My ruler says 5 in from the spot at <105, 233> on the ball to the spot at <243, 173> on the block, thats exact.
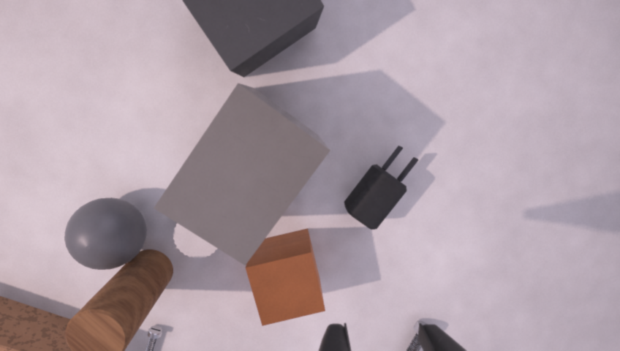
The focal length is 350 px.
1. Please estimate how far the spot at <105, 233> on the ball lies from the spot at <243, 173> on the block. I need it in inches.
5 in
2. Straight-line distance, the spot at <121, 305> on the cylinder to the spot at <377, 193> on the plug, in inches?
8 in
